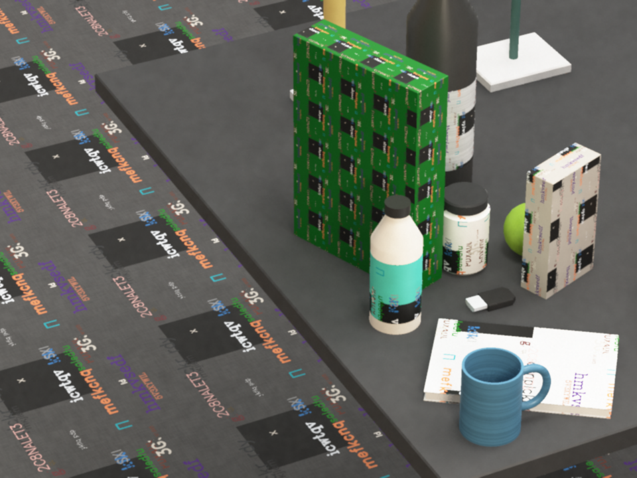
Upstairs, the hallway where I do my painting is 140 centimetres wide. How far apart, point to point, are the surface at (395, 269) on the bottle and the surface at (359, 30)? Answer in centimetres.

~73 centimetres

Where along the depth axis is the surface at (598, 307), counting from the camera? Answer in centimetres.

~311 centimetres

